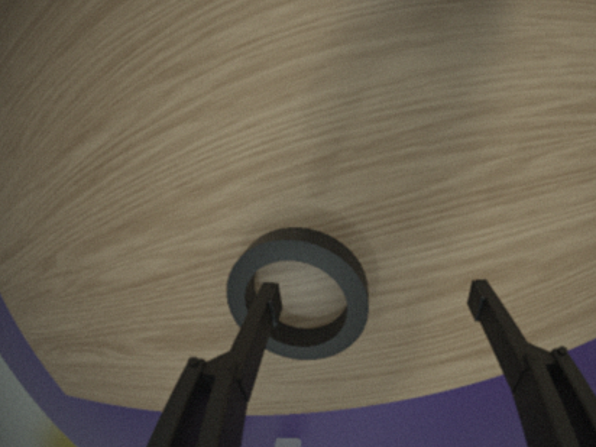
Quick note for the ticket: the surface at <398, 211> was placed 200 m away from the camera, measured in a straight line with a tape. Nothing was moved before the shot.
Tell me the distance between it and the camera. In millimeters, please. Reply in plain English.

200 m can't be right. It looks like about 199 mm.

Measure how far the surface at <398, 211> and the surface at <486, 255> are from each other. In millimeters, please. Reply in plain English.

About 78 mm.

